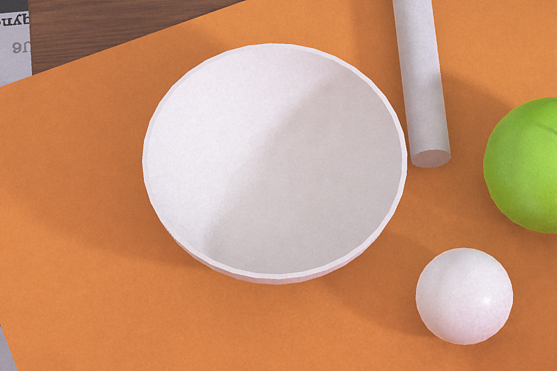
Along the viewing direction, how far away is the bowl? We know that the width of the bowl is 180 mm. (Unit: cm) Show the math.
Real span = 18.0 cm (given)
Opposite edges: (185, 250), (363, 73)
Span in the image = sqrt((363 - 185)**2 + (250 - 73)**2) = 251 px
Focal length ~ 1830 px
Depth = focal length * real span / span in the image = 1830 * 18.0 / 251 = 131.2 cm
